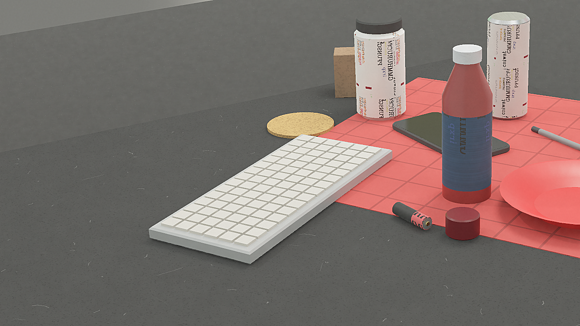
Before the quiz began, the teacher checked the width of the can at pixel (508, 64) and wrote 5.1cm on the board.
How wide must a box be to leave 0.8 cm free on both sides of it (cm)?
6.7 cm
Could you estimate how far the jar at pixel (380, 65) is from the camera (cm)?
About 134.2 cm
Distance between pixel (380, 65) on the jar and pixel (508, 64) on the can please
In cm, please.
About 16.2 cm
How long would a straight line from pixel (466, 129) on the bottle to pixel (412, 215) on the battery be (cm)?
About 10.8 cm
